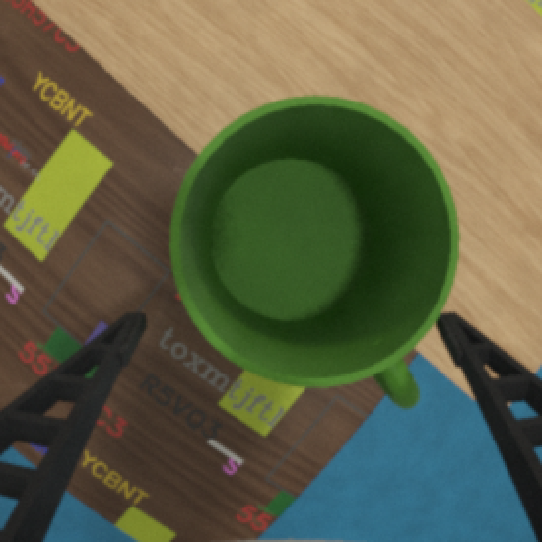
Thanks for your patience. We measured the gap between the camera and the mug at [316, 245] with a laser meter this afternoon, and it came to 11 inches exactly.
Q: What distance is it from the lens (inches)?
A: 11
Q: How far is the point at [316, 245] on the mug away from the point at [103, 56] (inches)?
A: 7
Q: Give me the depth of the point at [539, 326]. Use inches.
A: 12
